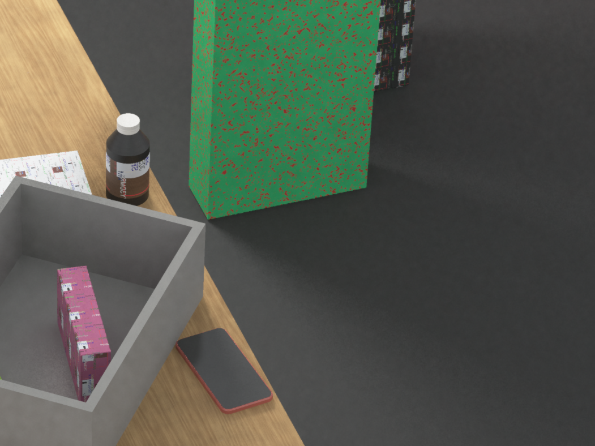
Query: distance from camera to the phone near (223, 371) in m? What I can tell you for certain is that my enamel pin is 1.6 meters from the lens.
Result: 3.7 meters.
